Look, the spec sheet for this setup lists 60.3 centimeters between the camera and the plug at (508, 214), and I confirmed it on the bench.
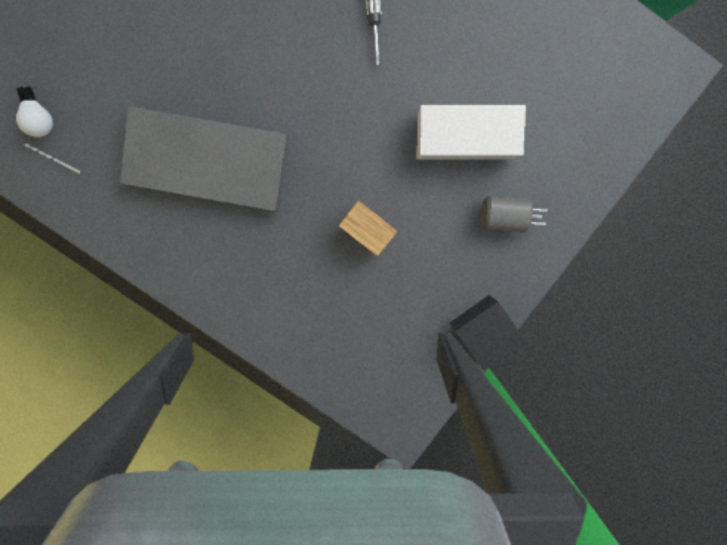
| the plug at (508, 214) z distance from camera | 60.3 centimeters. |
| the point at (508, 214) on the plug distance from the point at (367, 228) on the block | 17.9 centimeters. |
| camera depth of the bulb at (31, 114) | 60.3 centimeters. |
